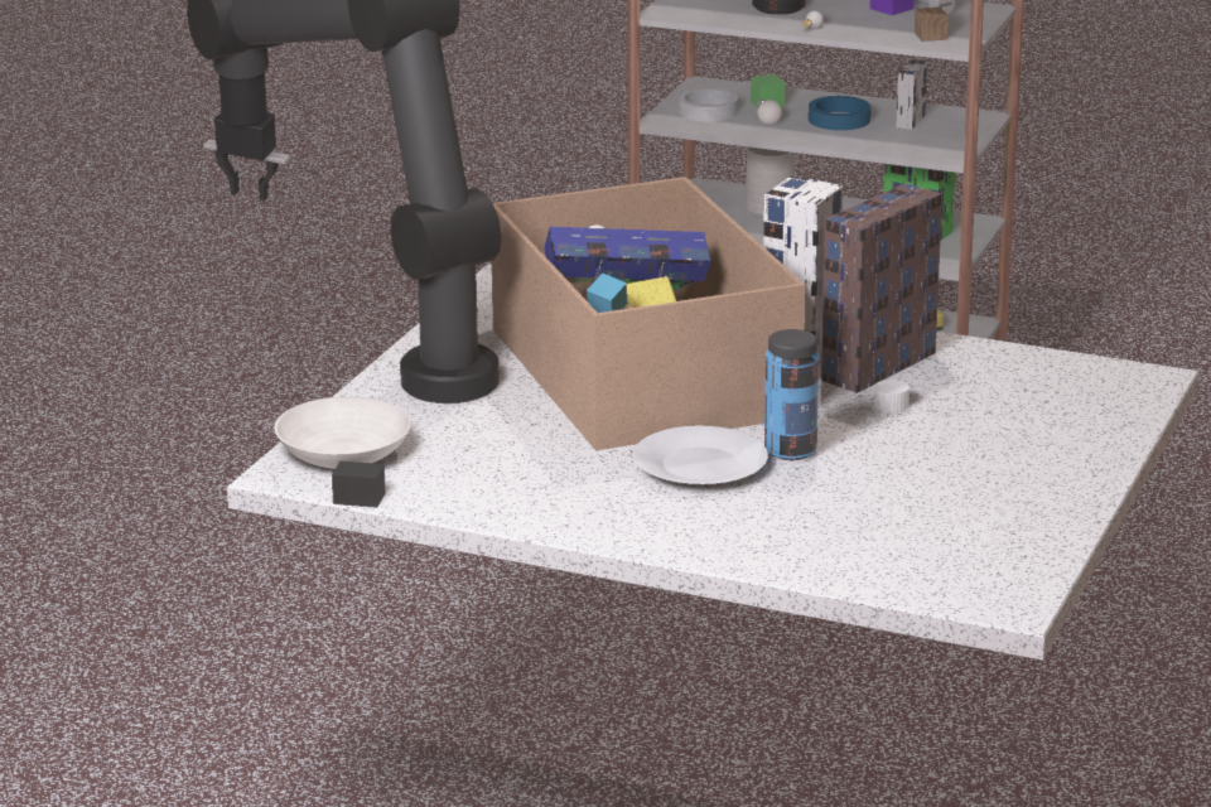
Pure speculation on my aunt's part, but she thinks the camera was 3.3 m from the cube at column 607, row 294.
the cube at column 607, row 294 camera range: 3.72 m.
